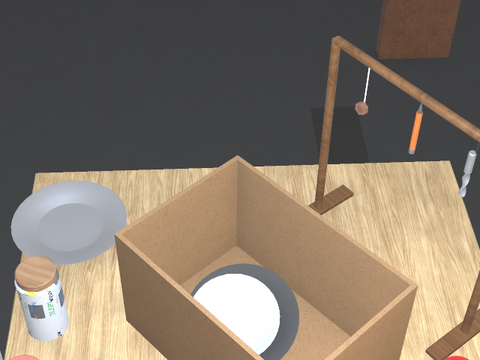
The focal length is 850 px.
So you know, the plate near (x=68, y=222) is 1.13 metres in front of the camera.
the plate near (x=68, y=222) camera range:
1.13 metres
